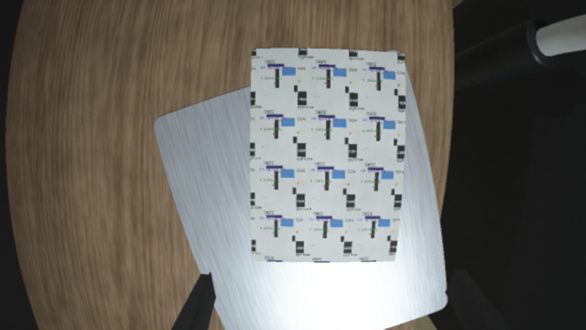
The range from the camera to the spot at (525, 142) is 57 cm.
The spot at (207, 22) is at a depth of 38 cm.
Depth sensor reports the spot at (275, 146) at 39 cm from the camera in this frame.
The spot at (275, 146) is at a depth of 39 cm.
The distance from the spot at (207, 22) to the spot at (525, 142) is 73 cm.
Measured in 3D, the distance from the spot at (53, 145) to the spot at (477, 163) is 107 cm.
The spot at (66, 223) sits 42 cm from the camera.
